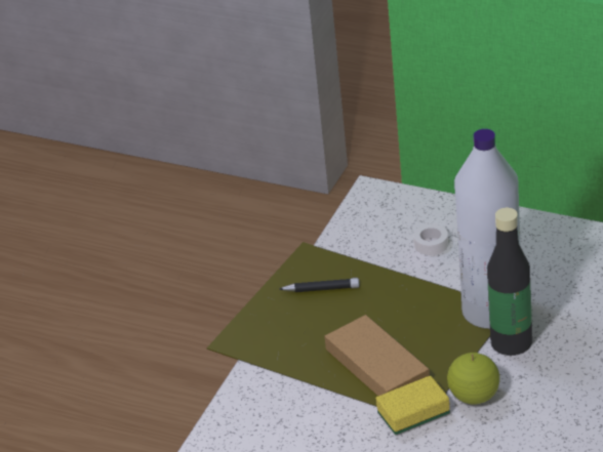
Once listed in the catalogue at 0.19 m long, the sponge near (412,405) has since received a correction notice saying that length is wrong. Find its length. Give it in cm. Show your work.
Distance from the camera ≈ 330.4 cm
Edges: (382, 417), (445, 392)
Apparent span = √((445 - 382)² + (417 - 392)²) = 68 px
Focal length ≈ 2410 px
Physical span = distance from the camera · apparent span / focal length = 330.4 · 68 / 2410 = 9.3 cm
